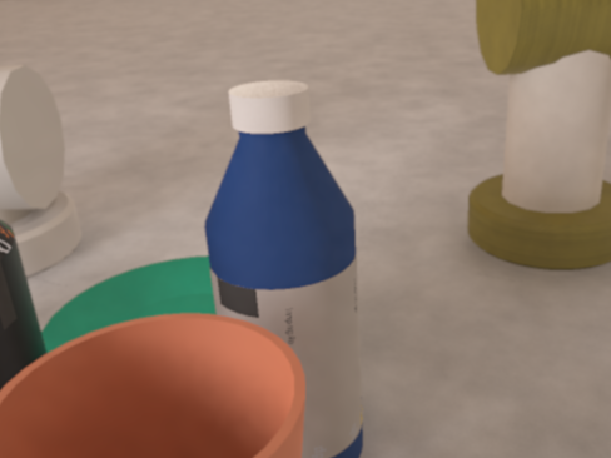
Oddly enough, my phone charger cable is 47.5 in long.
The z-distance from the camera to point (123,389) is 8.6 in.
